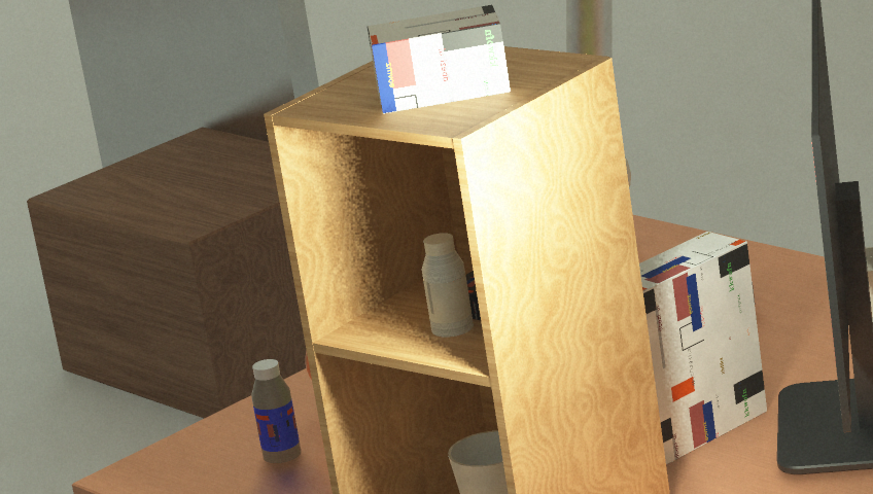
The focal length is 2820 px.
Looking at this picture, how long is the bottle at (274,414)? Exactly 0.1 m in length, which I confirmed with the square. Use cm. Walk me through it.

Actual size: about 10.0 cm (your figure)
So the length is 10.0 cm.
